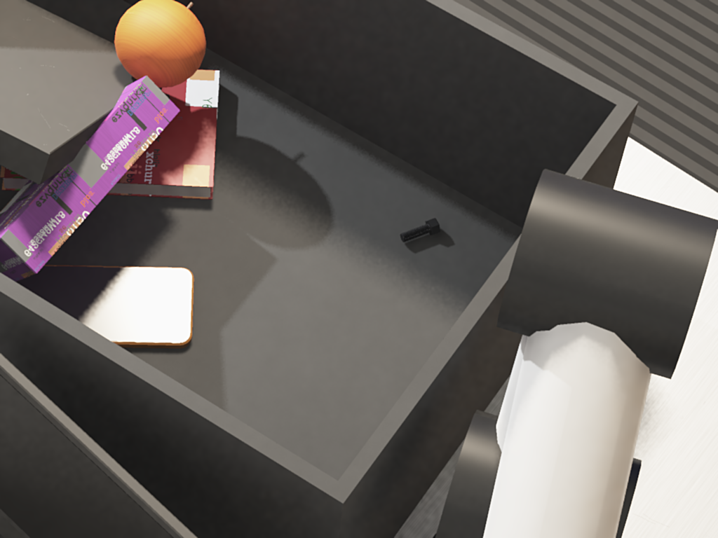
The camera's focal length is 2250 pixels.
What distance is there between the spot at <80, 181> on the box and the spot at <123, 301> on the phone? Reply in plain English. Approximately 0.11 metres.
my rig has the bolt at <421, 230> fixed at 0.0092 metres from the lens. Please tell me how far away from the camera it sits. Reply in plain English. It looks closer to 1.85 metres, so I'd double-check that 0.0092 metres.
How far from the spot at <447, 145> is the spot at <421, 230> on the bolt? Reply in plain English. roughly 0.07 metres
